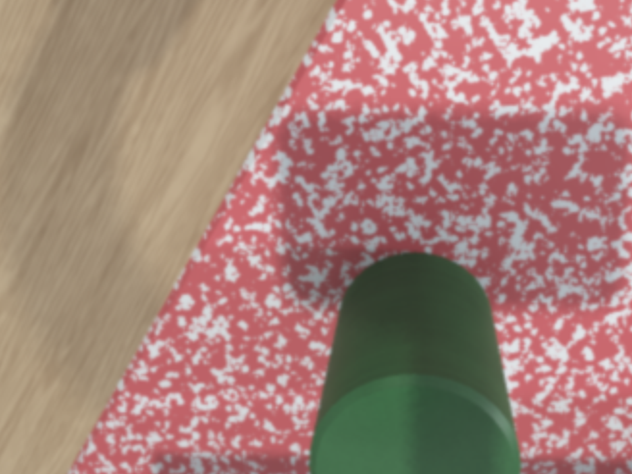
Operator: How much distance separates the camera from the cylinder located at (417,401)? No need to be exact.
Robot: It's roughly 14cm from the lens.
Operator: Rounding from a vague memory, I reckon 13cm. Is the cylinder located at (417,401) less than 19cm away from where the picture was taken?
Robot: yep
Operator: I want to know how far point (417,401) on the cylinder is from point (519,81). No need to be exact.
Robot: Approximately 8cm.
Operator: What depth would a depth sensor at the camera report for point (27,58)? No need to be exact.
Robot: It's about 112cm away.
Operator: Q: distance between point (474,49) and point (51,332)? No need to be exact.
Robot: Close to 122cm.
